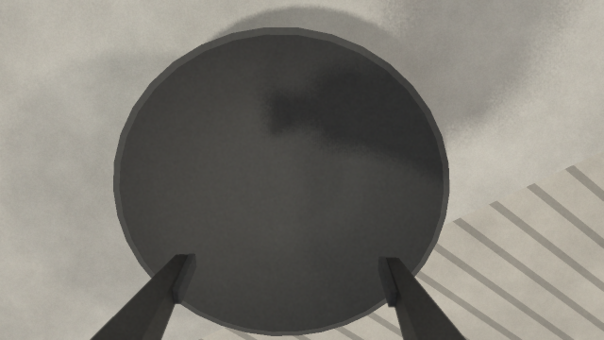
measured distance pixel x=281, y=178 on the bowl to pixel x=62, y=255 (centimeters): 15.1
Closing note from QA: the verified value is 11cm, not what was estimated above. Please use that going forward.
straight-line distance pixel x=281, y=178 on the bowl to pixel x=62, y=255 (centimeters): 11
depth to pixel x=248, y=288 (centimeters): 17.8
